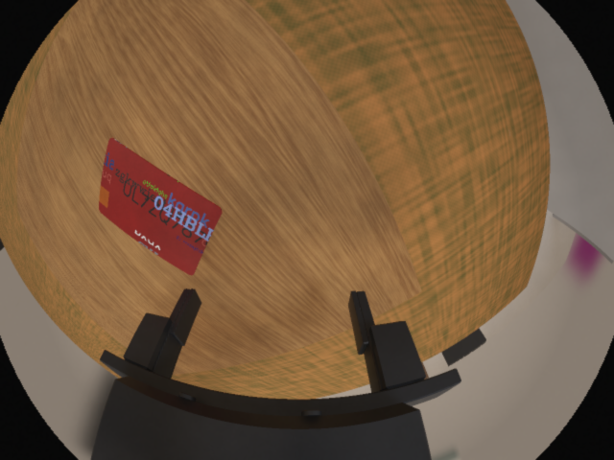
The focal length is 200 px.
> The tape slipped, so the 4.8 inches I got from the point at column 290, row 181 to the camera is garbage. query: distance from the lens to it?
Roughly 3.5 inches
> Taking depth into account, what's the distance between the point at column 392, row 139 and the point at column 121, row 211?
Roughly 6.2 inches
